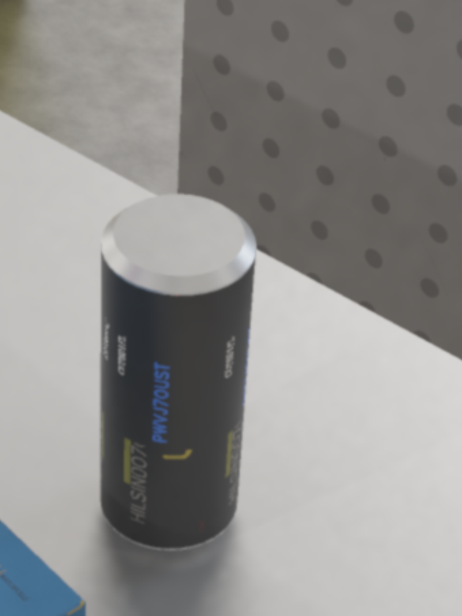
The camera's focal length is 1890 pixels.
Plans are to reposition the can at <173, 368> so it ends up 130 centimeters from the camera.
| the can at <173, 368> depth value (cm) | 65 |
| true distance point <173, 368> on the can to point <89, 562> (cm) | 10.1 |
